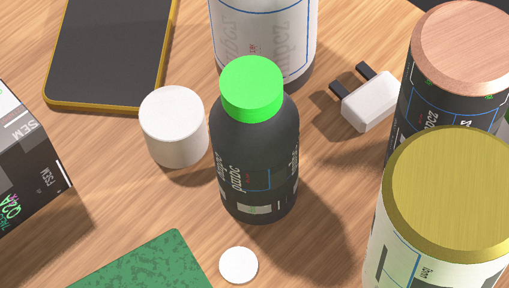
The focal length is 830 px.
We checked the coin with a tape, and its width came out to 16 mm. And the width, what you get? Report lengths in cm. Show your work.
Actual size = 1.6 cm (your figure)
Answer: 1.6 cm
